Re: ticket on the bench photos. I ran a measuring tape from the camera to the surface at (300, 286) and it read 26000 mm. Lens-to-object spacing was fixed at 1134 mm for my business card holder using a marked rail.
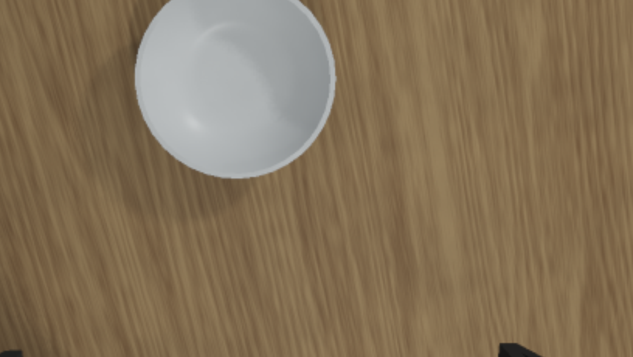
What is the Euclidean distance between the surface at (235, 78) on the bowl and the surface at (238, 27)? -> 30 mm
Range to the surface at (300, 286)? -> About 475 mm, going by the photo. Is 26000 mm a typo?
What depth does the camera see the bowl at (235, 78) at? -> 430 mm
